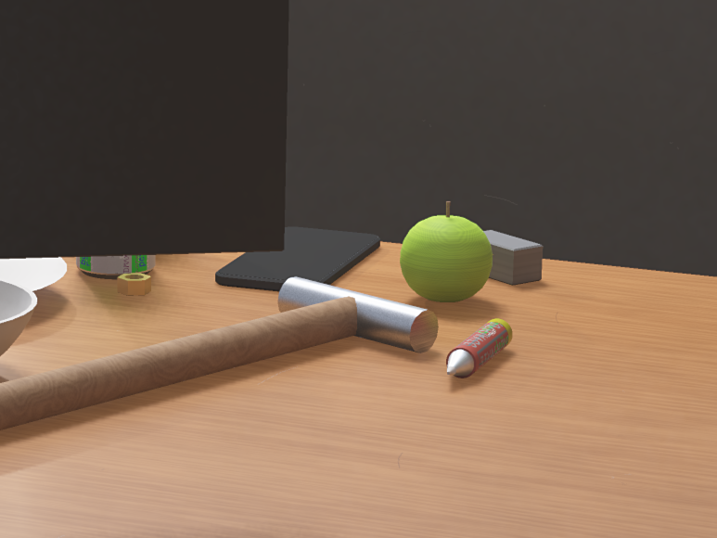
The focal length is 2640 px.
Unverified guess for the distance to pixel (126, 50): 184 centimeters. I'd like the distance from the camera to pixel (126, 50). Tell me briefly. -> That's 130 centimeters.
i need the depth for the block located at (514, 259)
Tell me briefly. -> It's 177 centimeters away.
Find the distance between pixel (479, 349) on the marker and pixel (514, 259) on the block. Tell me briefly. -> Close to 22 centimeters.
